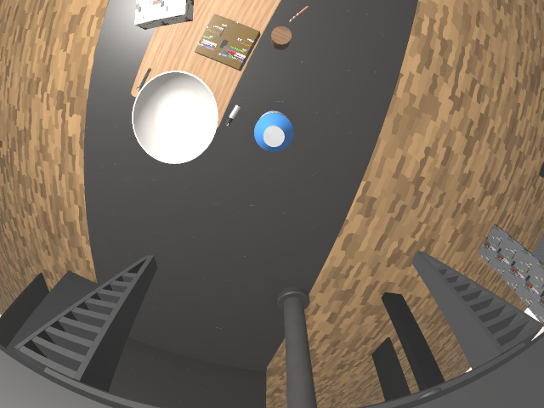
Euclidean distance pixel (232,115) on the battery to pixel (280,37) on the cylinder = 17.3 cm
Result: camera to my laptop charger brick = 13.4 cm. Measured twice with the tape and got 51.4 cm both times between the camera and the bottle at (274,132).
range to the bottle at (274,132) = 51.4 cm
